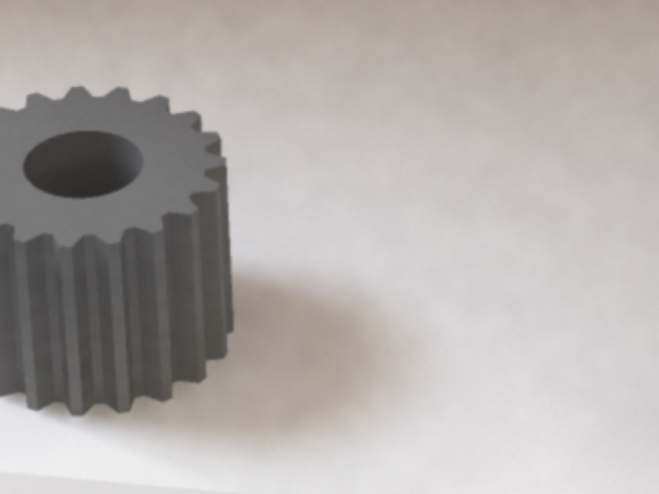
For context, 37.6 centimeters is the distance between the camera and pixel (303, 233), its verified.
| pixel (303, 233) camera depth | 37.6 centimeters |
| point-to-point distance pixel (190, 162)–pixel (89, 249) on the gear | 1.2 centimeters |
